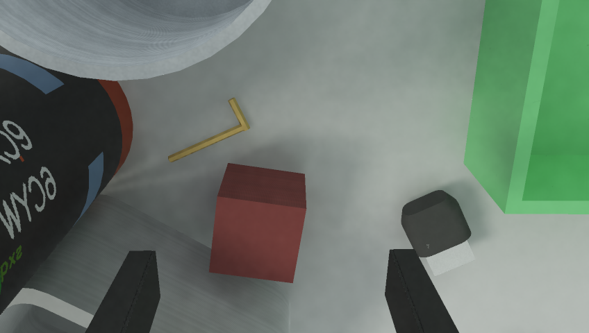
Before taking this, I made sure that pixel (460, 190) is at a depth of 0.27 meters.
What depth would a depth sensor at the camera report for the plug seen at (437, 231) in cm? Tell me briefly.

The camera is separated from the plug seen at (437, 231) by 25.9 cm.

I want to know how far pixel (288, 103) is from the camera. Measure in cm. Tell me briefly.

Along the camera's viewing axis, pixel (288, 103) is 25.3 cm out.

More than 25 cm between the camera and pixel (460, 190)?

Yes.

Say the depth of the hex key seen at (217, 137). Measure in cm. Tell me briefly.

Along the camera's viewing axis, the hex key seen at (217, 137) is 25.6 cm out.

